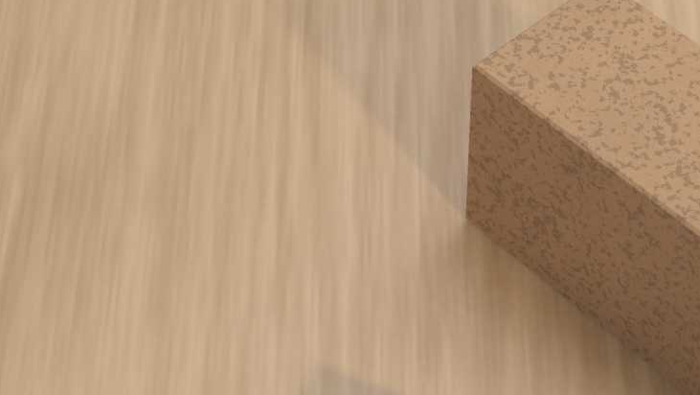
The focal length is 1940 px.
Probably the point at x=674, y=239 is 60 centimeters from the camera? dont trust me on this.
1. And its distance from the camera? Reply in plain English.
Seen from the camera, the point at x=674, y=239 lies at a depth of 45.1 centimeters.
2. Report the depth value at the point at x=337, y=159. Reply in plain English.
Seen from the camera, the point at x=337, y=159 lies at a depth of 53.9 centimeters.
